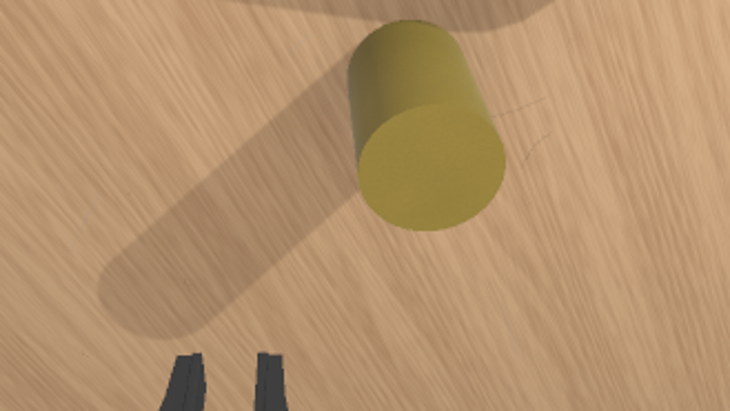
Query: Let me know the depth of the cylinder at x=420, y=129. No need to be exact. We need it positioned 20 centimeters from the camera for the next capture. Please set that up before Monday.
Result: 17 centimeters
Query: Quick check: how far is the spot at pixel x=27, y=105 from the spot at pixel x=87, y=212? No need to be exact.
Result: 4 centimeters
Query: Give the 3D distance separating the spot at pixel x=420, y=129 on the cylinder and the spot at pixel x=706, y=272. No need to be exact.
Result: 14 centimeters
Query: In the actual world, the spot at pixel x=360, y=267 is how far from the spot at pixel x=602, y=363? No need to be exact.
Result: 10 centimeters
